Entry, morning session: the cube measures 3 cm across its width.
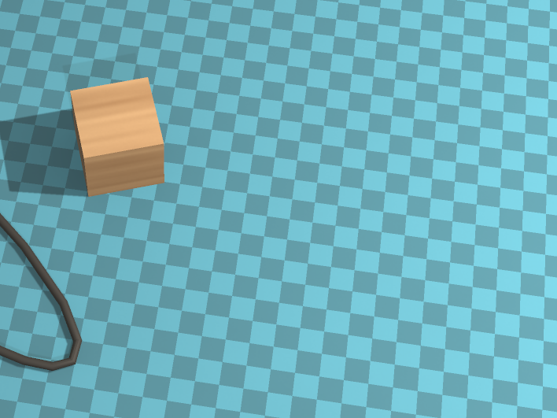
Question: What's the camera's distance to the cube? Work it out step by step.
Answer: True size ~ 3.0 cm (your figure)
Endpoints: (78, 144), (160, 128)
Apparent size = sqrt((160 - 78)**2 + (144 - 128)**2) = 84 px
Focal length ~ 1310 px
Depth = focal length * true size / apparent size = 1310 * 3.0 / 84 = 46.8 cm
